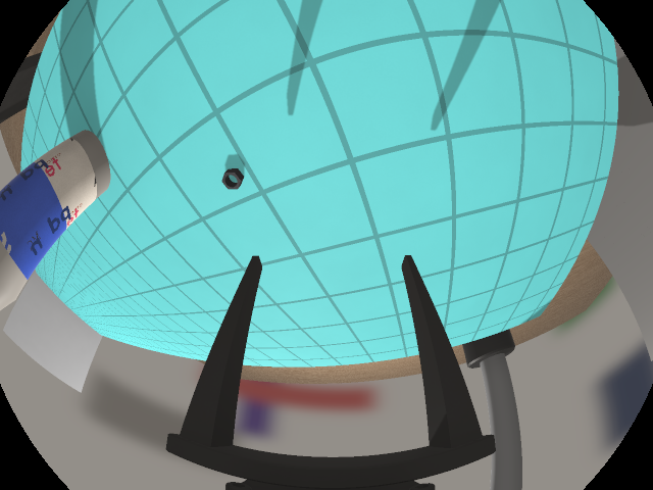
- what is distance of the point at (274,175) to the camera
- 103 mm
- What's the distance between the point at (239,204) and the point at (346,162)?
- 63 mm
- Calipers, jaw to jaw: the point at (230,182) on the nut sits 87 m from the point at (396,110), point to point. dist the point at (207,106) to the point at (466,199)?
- 141 mm
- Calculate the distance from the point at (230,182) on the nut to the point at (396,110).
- It looks closer to 87 mm, so I'd double-check that 87 m.
